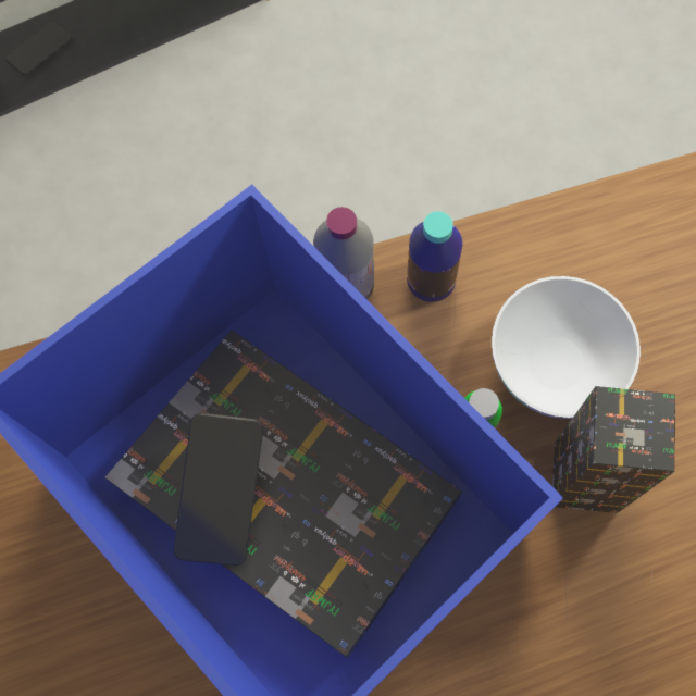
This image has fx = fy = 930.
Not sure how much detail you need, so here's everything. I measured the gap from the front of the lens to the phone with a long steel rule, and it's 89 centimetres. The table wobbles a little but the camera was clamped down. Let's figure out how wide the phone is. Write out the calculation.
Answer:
Distance from the camera = 89.0 cm (as stated)
Endpoints: (182, 485), (254, 494)
Span in the image = sqrt((254 - 182)^2 + (494 - 485)^2) = 73 px
True span = distance from the camera * span in the image / focal length = 89.0 * 73 / 930 = 7.0 cm
